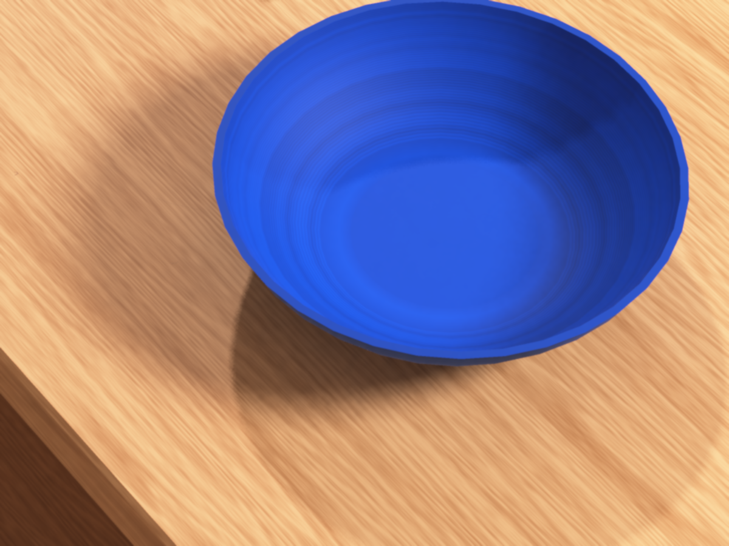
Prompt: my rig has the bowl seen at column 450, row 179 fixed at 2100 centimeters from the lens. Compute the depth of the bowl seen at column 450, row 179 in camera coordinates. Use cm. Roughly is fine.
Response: I think there's been a mix-up: it looks like 85 centimeters, not 2100 centimeters.

